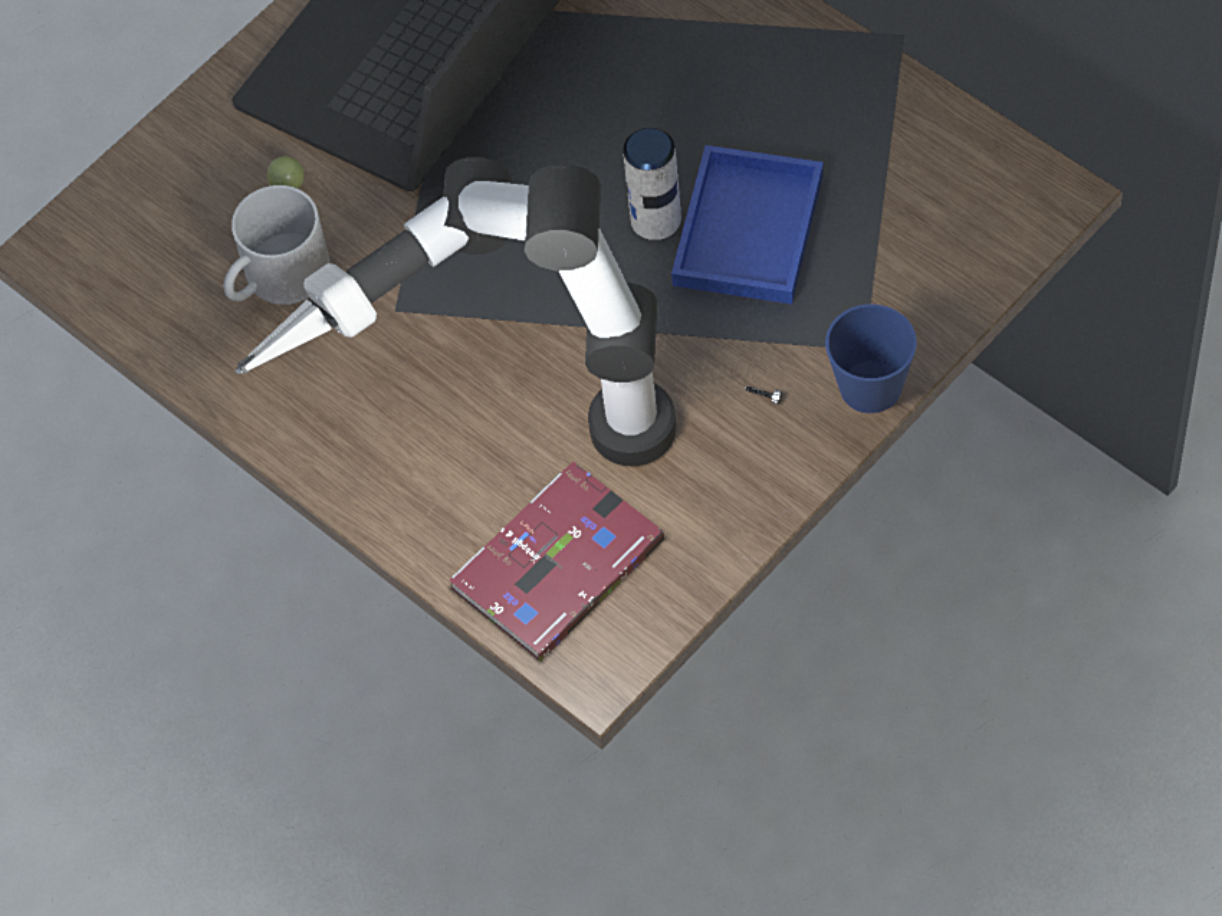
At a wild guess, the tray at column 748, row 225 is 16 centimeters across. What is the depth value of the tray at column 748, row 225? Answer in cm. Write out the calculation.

Real span ~ 13.2 cm
Endpoints: (688, 209), (807, 238)
Apparent span = sqrt((807 - 688)**2 + (238 - 209)**2) = 122 px
Focal length ~ 3230 px
Depth = focal length * real span / apparent span = 3230 * 13.2 / 122 = 349.5 cm
